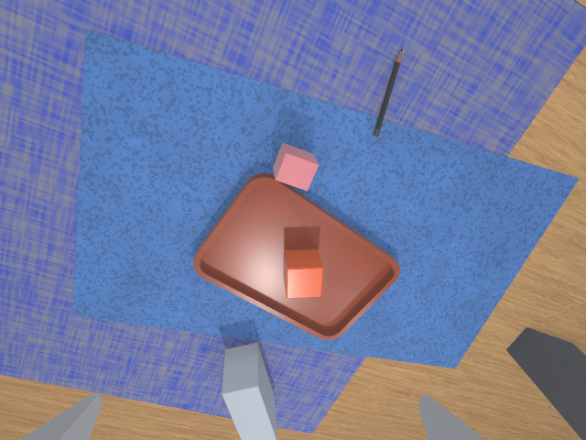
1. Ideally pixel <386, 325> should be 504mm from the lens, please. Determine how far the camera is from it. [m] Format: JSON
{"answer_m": 0.579}
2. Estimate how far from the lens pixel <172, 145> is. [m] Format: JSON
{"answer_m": 0.415}
